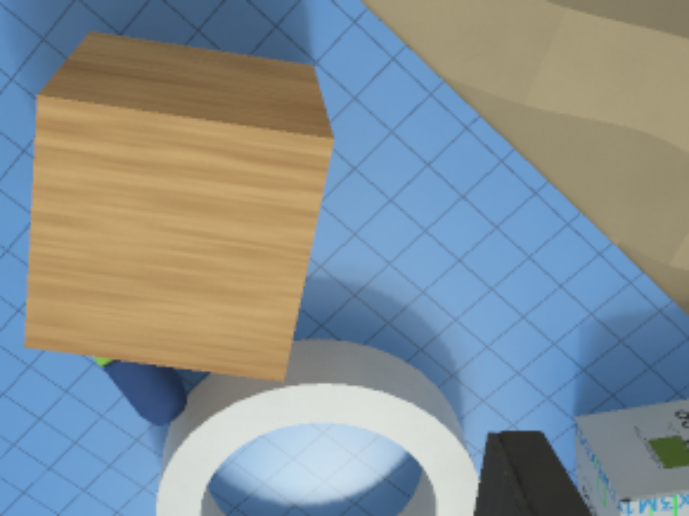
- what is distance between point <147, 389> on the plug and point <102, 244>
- 8.5 cm
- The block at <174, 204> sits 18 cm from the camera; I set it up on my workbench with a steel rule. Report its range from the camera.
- 18 cm
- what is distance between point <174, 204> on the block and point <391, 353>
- 12.1 cm
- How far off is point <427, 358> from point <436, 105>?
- 8.7 cm
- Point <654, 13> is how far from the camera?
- 23.8 cm
